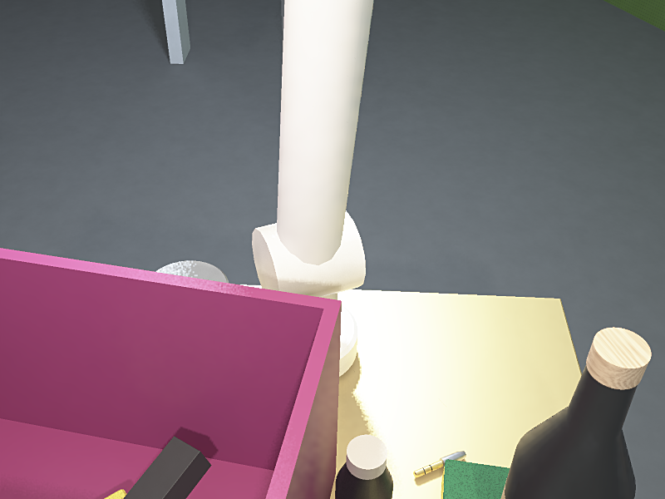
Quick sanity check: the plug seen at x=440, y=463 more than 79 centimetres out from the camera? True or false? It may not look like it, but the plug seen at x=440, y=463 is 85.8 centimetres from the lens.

True.

